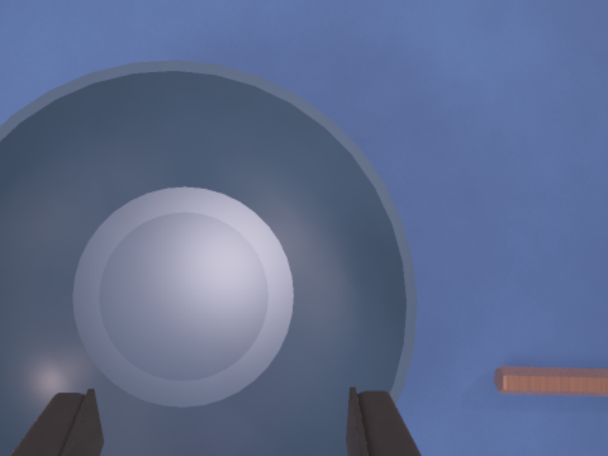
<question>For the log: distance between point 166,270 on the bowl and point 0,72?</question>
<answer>Around 8.7 cm</answer>
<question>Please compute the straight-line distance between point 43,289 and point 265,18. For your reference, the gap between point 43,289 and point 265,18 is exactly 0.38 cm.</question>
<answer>0.38 cm can't be right. It looks like about 11.7 cm.</answer>
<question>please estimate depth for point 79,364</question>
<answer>Around 18 cm</answer>
